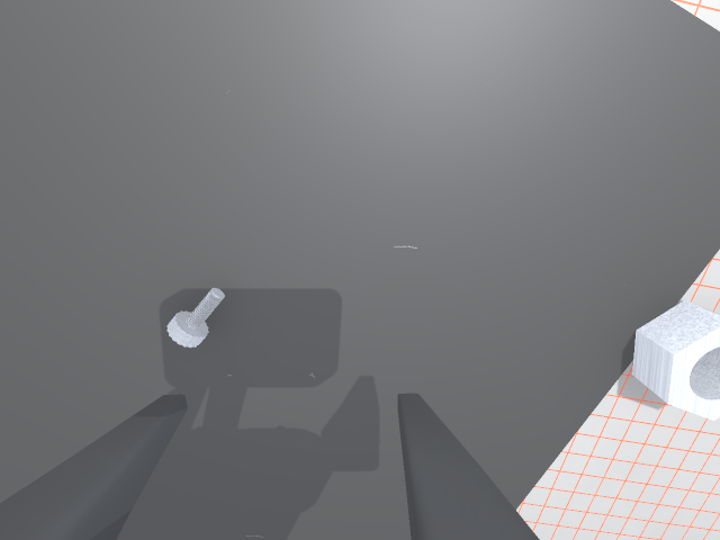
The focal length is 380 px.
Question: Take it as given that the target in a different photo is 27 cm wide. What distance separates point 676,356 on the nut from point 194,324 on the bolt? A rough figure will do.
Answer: 18 cm.

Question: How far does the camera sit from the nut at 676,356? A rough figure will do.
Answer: 14 cm.

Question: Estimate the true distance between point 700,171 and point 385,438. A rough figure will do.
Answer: 17 cm.

